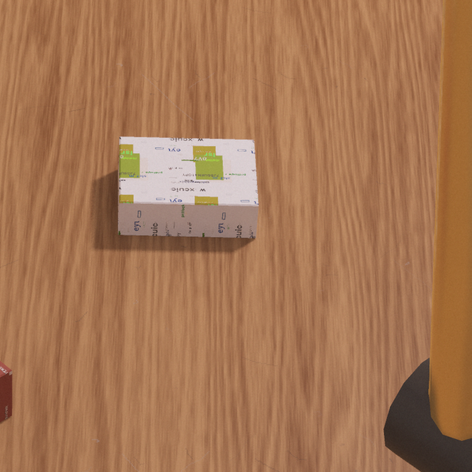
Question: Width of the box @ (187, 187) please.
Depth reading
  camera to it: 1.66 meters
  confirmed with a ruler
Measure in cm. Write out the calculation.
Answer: Depth ≈ 166.0 cm, as given
Opposite edges: (118, 185), (257, 189)
Span in the image = √((257 − 118)² + (189 − 185)²) = 139 px
Focal length ≈ 2560 px
Real span = depth × span in the image / focal length = 166.0 × 139 / 2560 = 9.0 cm
